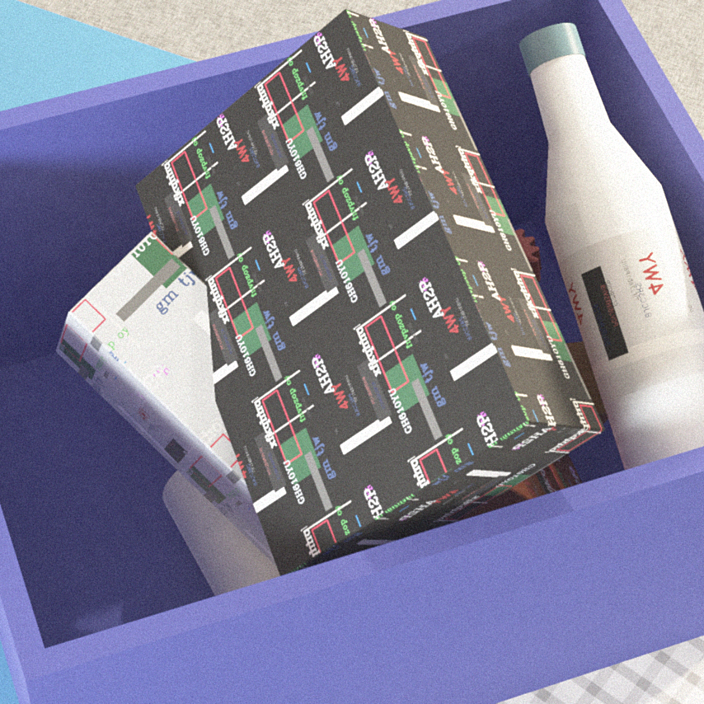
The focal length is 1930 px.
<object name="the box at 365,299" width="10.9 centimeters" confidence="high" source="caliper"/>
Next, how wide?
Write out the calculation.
Physical size ≈ 10.9 cm (as stated)
No estimate is needed, so the answer is 10.9 cm.
